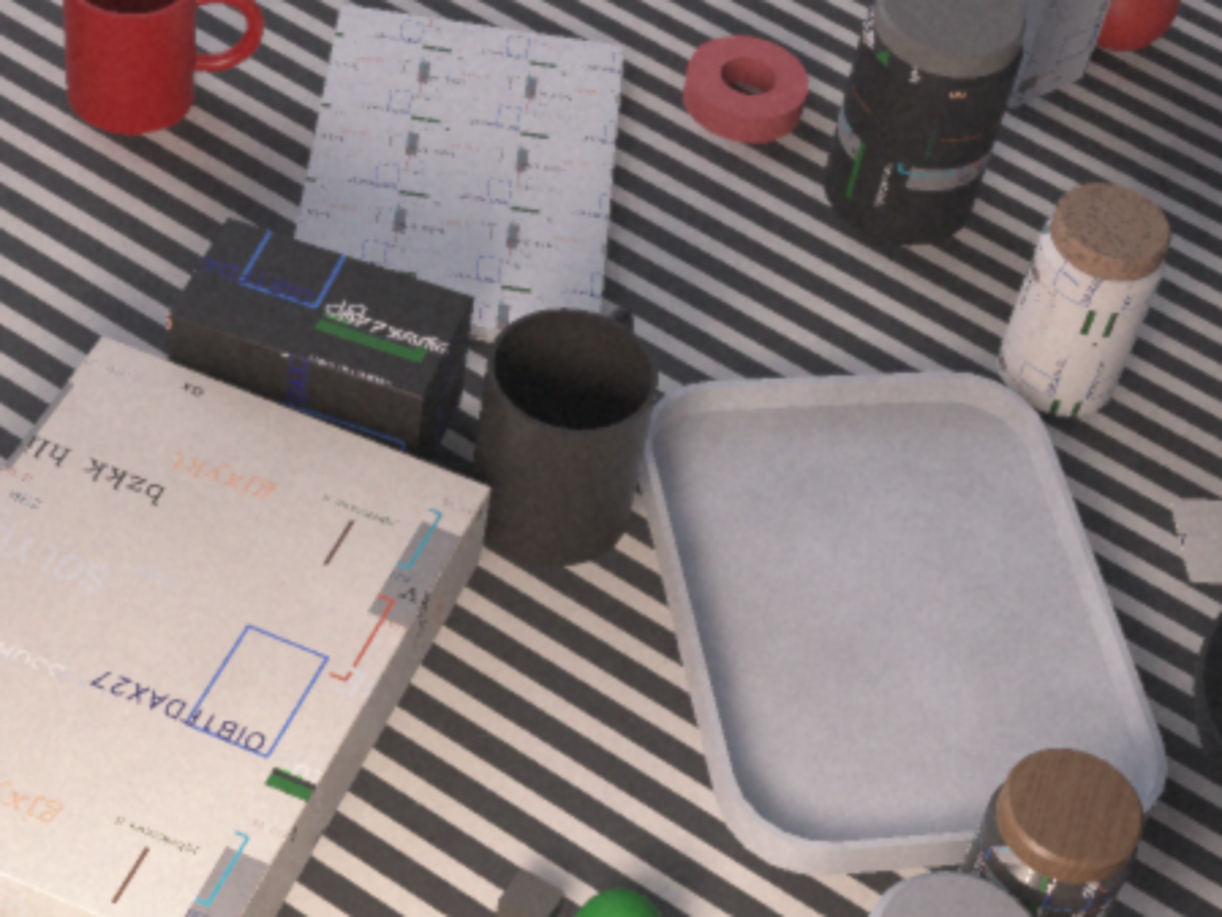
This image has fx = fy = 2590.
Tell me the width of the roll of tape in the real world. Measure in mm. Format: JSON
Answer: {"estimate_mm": 67}
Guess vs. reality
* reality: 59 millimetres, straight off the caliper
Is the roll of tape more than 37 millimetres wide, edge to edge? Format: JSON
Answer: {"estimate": true}
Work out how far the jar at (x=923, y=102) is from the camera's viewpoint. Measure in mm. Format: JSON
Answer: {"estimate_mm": 1172}
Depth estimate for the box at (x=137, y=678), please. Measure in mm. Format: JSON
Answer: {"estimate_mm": 971}
